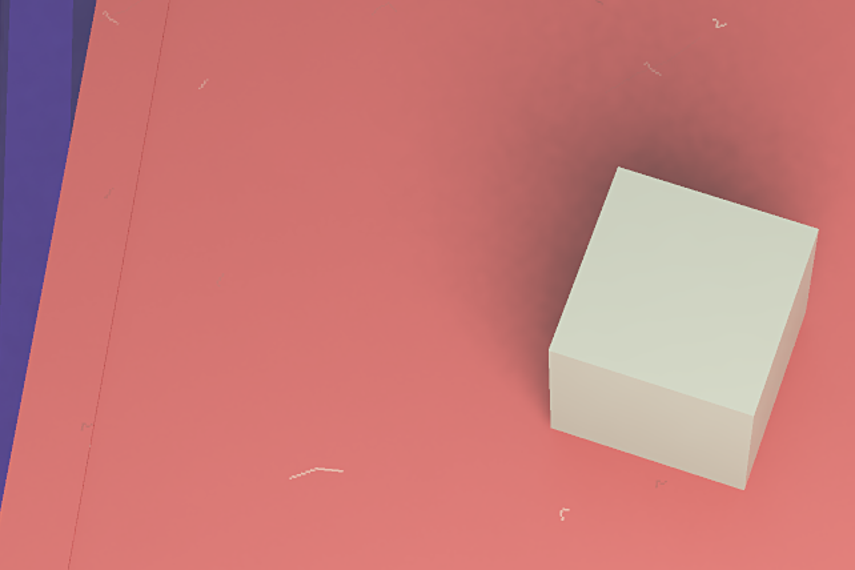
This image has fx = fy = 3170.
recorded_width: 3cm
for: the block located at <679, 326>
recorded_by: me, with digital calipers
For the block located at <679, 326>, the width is 3cm.
